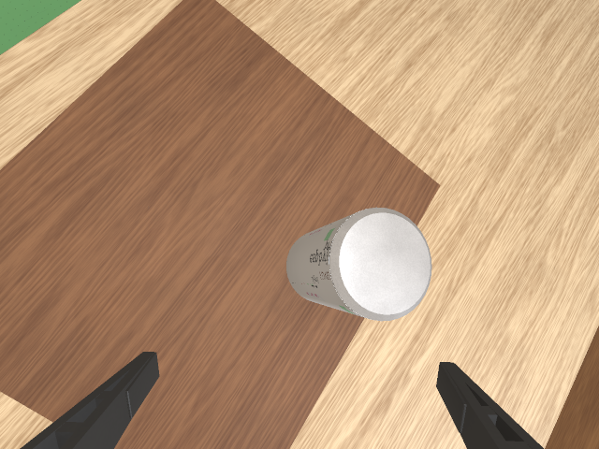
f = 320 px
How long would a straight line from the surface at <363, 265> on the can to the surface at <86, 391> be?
9 inches
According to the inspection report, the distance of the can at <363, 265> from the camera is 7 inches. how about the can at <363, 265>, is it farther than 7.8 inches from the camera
no
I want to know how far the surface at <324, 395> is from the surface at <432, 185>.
9.3 inches
